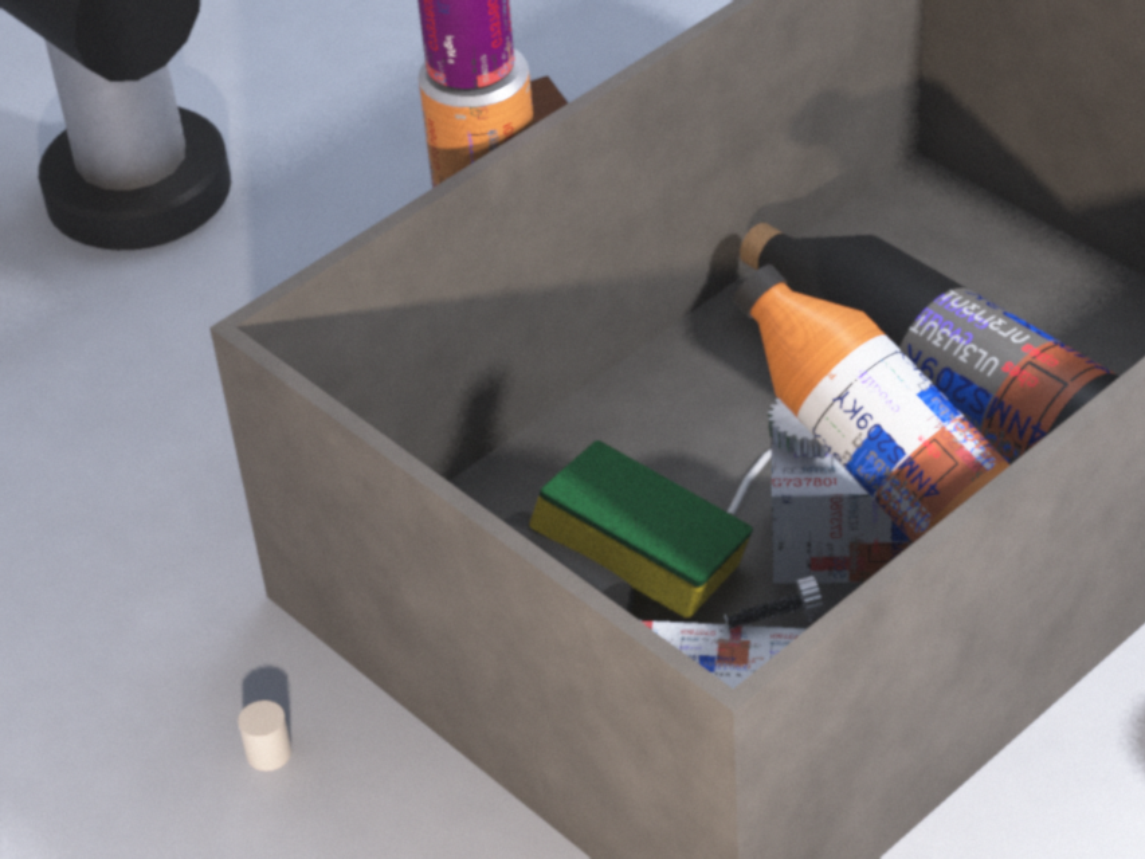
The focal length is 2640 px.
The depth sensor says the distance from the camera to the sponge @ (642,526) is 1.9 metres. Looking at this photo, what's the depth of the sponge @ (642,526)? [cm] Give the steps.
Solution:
Depth: about 190.0 cm (as stated)
Answer: 190.0 cm
